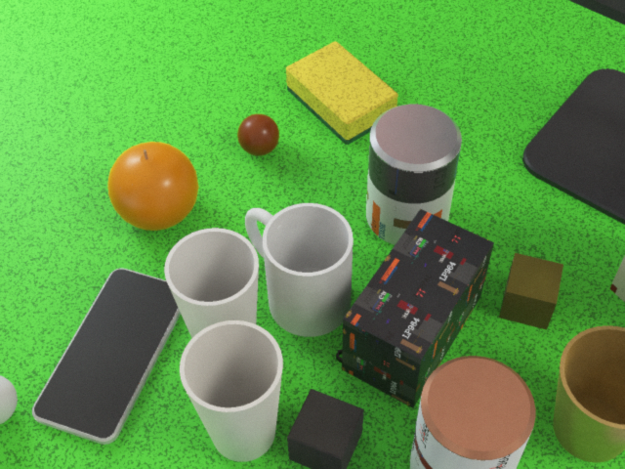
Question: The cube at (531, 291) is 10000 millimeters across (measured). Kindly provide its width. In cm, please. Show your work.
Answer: 10000 millimeters can't be right, so I'll go by the picture.
Distance from the camera ≈ 71.3 cm
Endpoints: (506, 284), (557, 297)
Span in the image = √((557 − 506)² + (297 − 284)²) = 53 px
Focal length ≈ 900 px
True span = distance from the camera × span in the image ÷ focal length = 71.3 × 53 ÷ 900 = 4.2 cm
